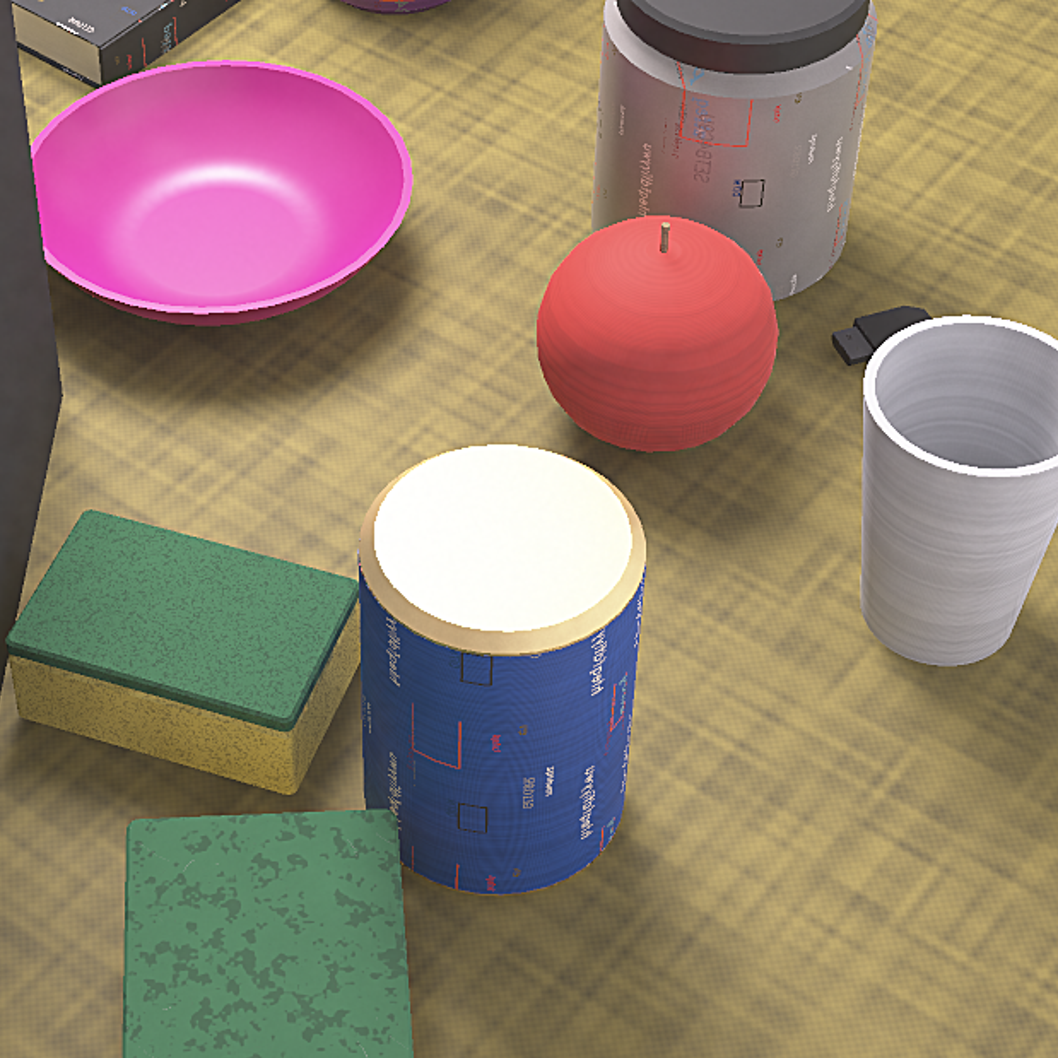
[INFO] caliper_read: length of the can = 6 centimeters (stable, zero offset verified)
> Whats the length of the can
6 centimeters
